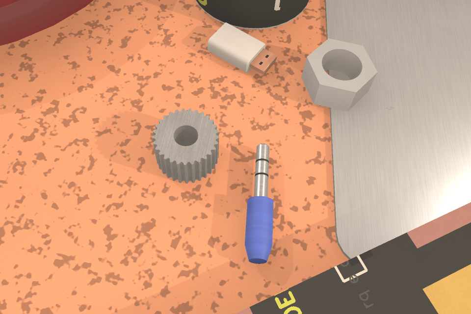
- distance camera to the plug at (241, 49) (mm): 254
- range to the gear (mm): 225
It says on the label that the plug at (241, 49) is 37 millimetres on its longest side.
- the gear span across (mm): 30
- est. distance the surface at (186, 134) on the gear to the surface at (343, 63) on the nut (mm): 97
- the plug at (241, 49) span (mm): 37
